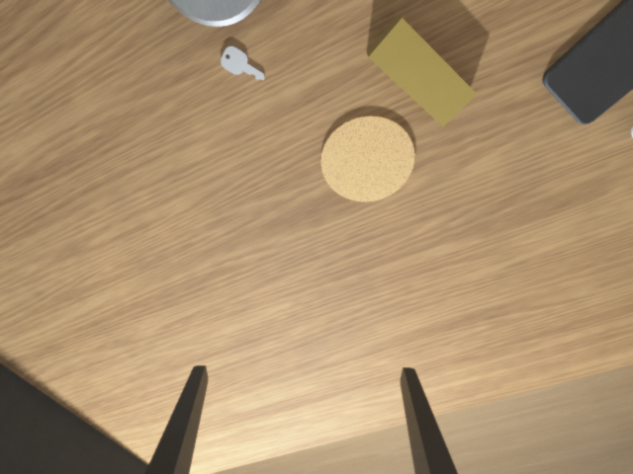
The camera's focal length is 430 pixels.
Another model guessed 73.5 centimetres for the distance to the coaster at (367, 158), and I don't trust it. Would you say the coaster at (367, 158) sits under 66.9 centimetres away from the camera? yes
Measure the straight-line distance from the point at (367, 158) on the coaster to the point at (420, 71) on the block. 9.4 centimetres
